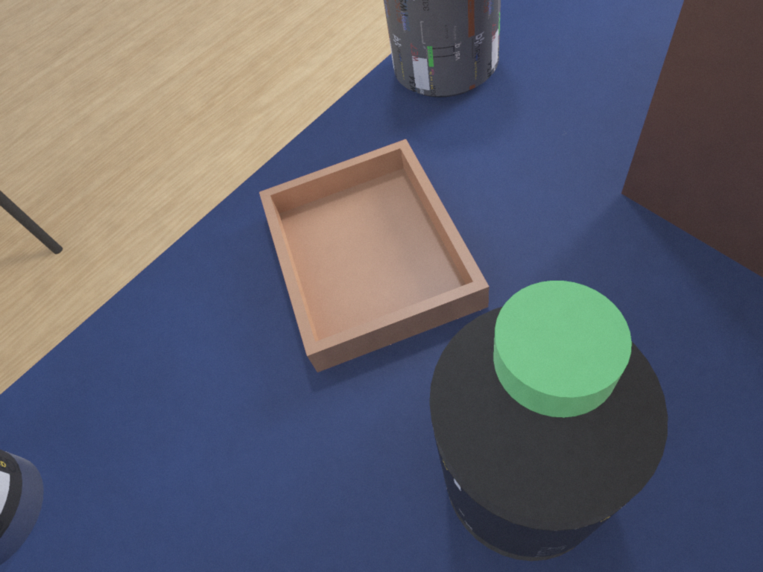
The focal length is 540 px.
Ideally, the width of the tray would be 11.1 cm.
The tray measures 9.6 cm across.
